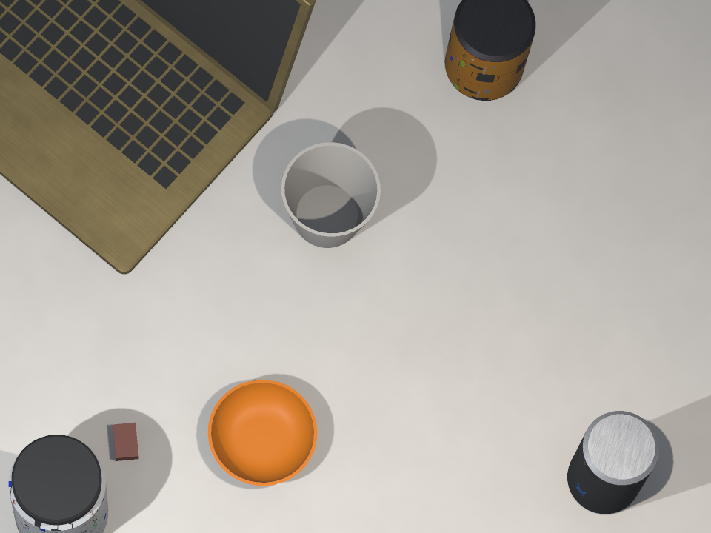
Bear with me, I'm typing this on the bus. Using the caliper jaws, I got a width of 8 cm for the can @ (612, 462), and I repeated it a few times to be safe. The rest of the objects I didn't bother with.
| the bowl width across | 12 cm. |
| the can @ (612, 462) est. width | 8 cm. |
